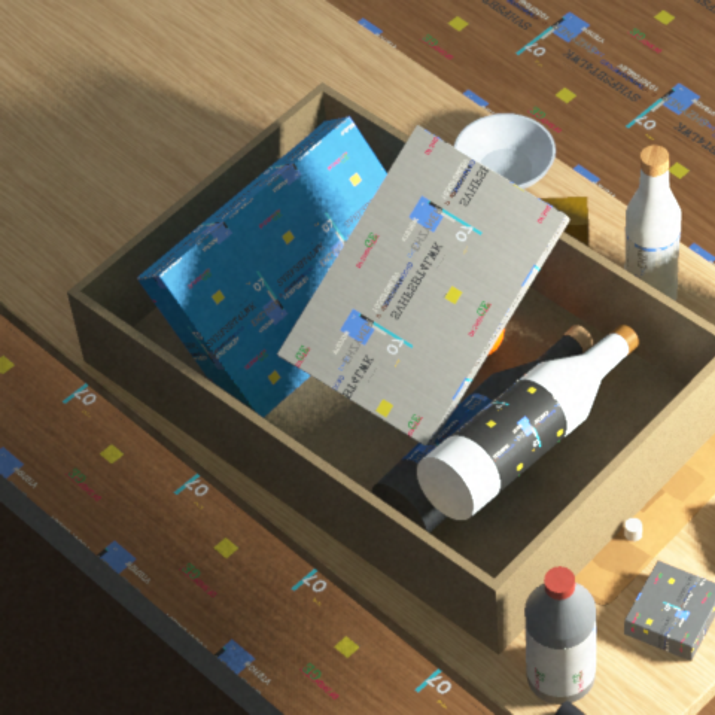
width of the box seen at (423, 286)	0.6 ft
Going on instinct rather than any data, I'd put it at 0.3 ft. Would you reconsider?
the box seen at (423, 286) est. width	0.6 ft
